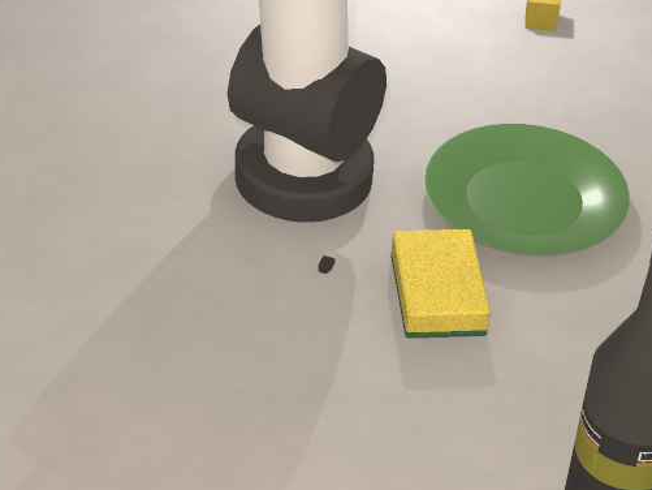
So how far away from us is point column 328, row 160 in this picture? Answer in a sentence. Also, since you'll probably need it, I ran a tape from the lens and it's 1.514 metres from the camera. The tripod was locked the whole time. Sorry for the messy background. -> The camera is 1.514 metres from point column 328, row 160.
